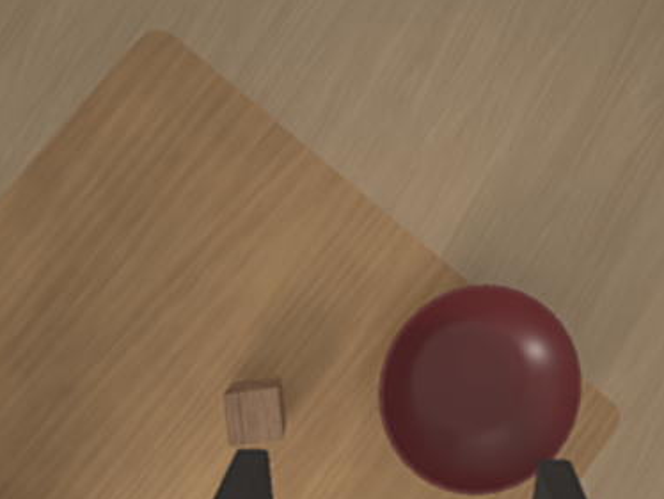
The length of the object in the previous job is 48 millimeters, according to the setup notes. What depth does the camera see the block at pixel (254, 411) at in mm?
314 millimeters
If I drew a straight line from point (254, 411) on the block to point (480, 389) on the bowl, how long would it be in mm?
161 millimeters
